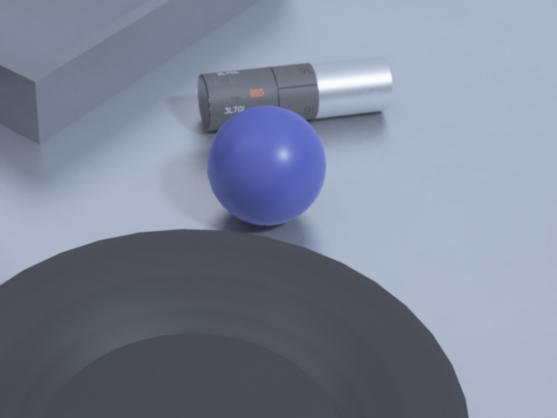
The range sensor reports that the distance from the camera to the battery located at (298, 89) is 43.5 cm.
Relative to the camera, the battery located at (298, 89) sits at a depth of 43.5 cm.
